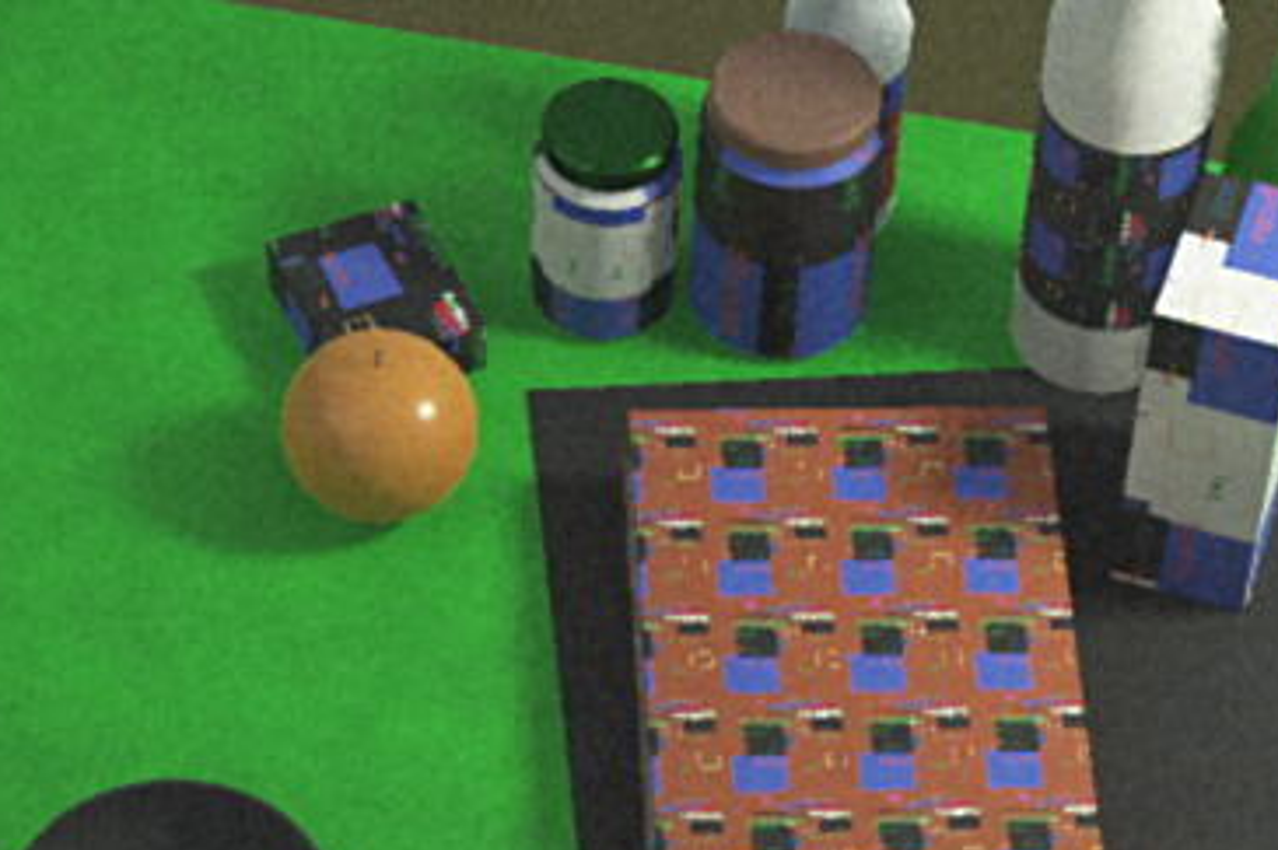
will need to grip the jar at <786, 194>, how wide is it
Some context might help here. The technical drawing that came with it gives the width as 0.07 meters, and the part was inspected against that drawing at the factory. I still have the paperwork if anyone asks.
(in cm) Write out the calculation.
True span ≈ 7.0 cm (given)
There's nothing to calculate: the width is 7.0 cm.
